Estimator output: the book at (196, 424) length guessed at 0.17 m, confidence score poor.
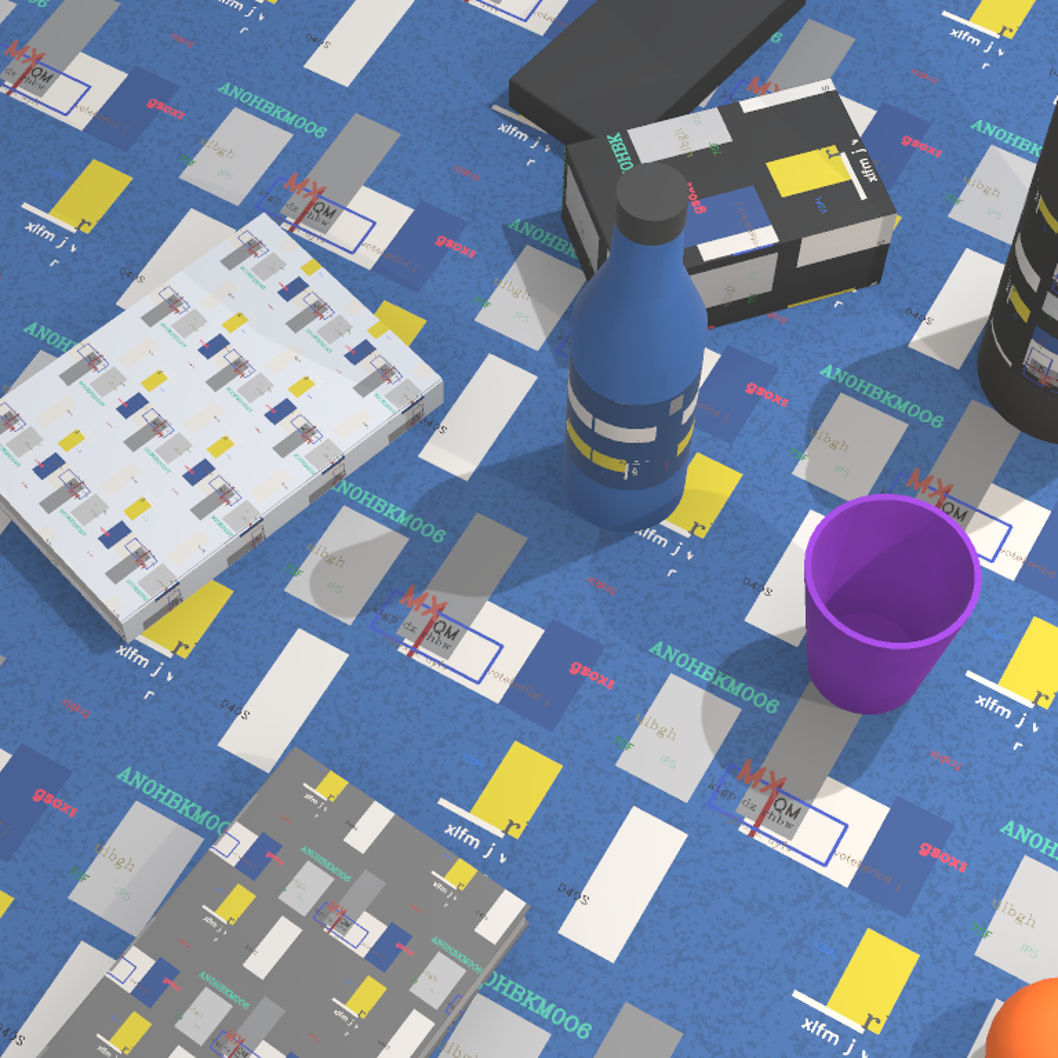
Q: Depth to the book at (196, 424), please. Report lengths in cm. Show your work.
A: Real span ≈ 20.4 cm
Endpoints: (33, 543), (354, 298)
Span in the image = √((354 − 33)² + (543 − 298)²) = 404 px
Focal length ≈ 2500 px
Depth = focal length × real span ÷ span in the image = 2500 × 20.4 ÷ 404 = 126.2 cm
